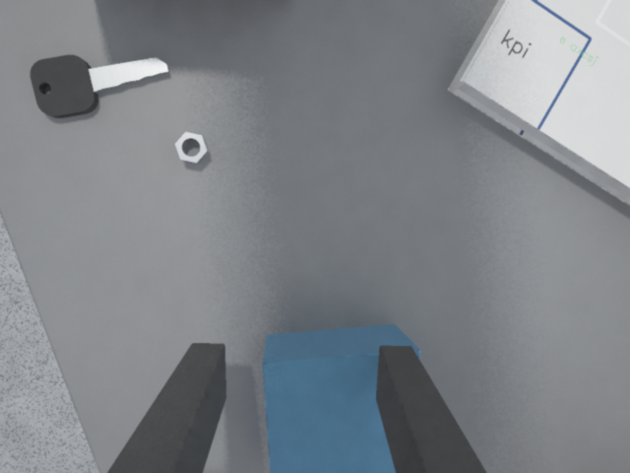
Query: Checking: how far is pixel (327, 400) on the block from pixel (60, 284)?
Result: 10 centimetres
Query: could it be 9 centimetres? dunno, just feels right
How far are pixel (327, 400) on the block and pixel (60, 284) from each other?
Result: 10 centimetres
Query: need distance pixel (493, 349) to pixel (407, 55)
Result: 12 centimetres
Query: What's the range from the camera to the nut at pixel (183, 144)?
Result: 14 centimetres
